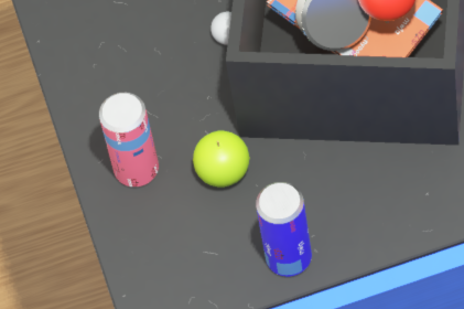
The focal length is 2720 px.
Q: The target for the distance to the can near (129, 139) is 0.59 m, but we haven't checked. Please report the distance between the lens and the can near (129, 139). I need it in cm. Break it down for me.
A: Real span ~ 5.1 cm
Edge pixels: (107, 145), (151, 134)
Apparent span = sqrt((151 - 107)**2 + (145 - 134)**2) = 45 px
Depth = focal length * real span / apparent span = 2720 * 5.1 / 45 = 308.3 cm
